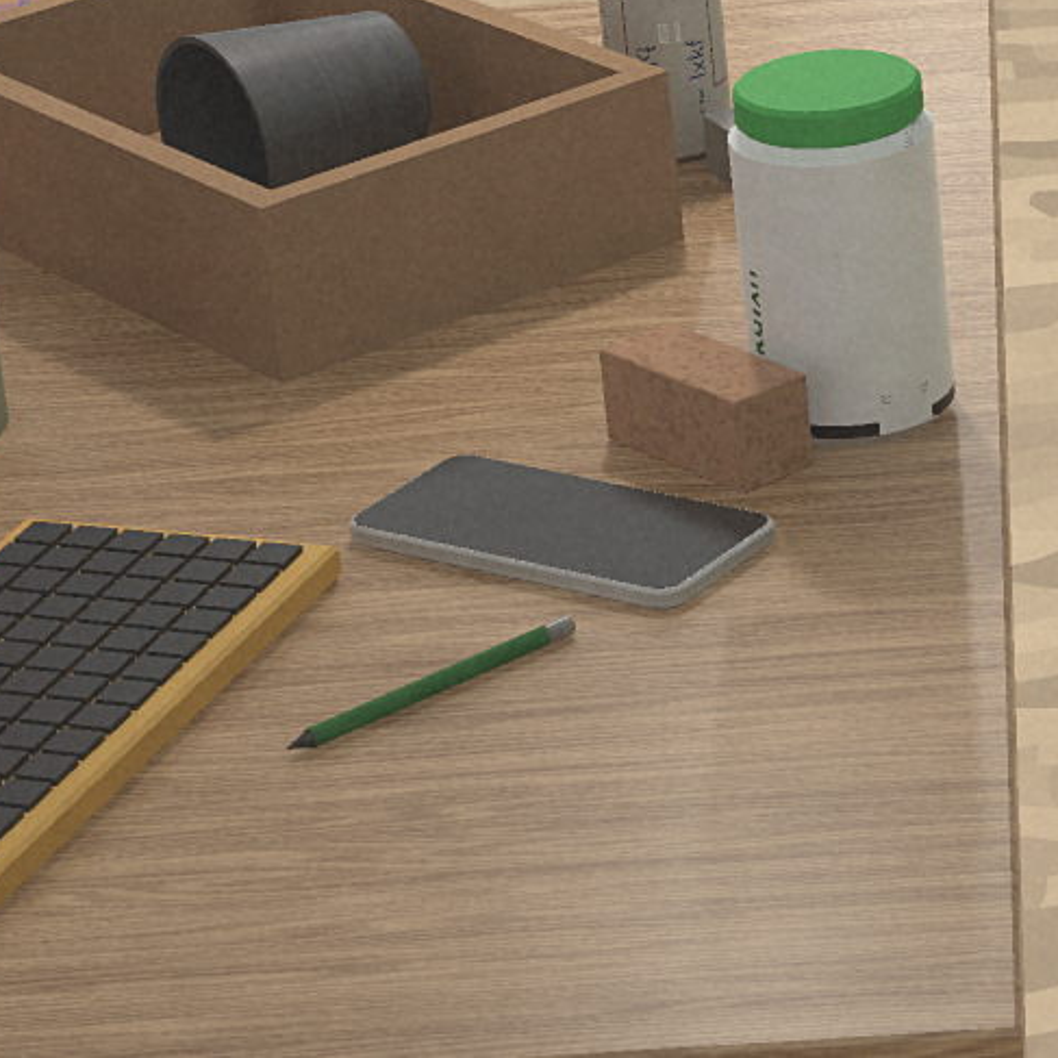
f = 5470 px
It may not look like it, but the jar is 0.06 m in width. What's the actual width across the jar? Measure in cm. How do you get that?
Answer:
True size = 6.0 cm (from the question)
Answer: 6.0 cm
